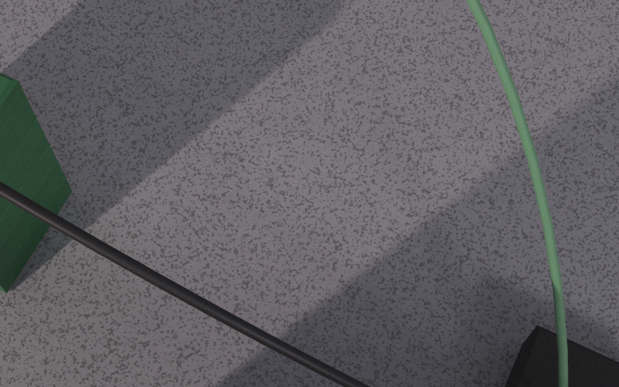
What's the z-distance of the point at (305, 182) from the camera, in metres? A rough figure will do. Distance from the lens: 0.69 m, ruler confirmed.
0.69 m
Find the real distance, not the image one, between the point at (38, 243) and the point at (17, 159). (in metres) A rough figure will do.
about 0.1 m
